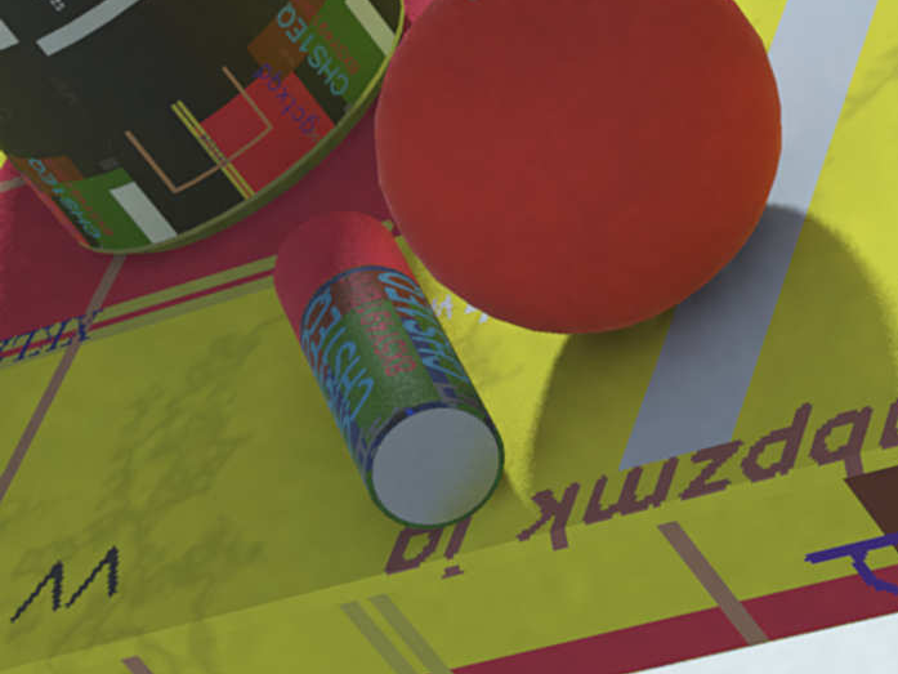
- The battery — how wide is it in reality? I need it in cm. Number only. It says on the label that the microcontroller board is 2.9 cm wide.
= 2
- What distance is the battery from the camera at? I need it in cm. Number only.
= 60.3
